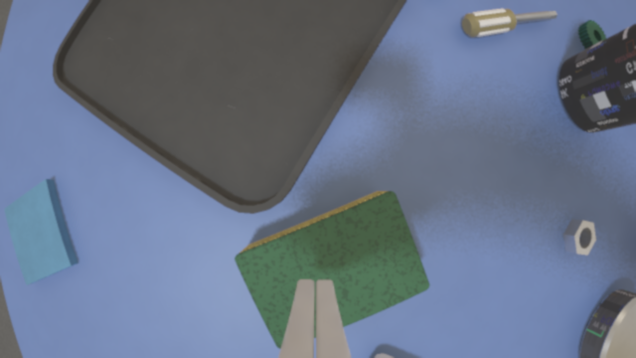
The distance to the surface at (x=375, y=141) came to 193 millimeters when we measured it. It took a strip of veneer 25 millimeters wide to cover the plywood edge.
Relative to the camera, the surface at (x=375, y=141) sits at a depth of 193 millimeters.
